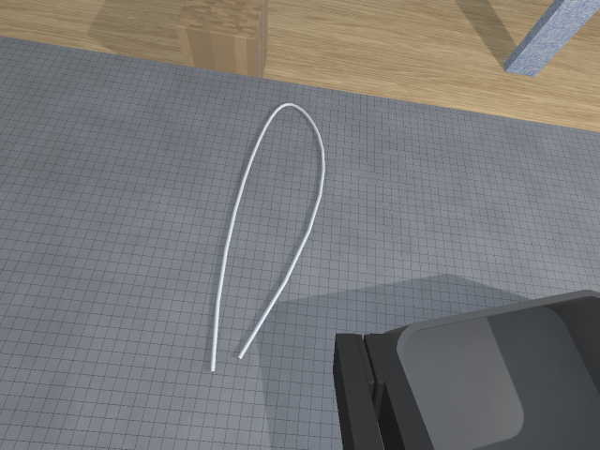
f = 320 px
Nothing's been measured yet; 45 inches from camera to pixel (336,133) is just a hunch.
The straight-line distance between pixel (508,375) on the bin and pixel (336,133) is 14 inches.
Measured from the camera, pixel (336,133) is 17 inches away.
